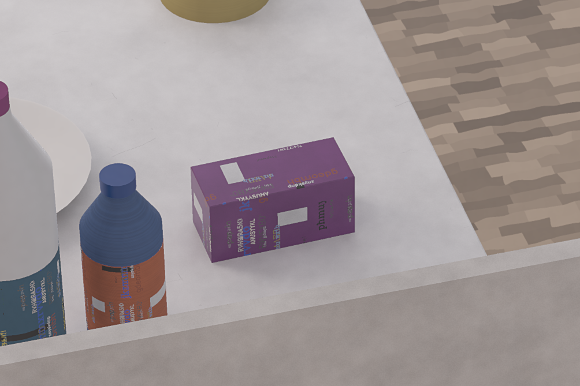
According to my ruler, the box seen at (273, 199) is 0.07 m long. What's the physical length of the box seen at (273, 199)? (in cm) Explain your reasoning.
Actual size = 7.0 cm (as stated)
There's nothing to calculate: the length is 7.0 cm.
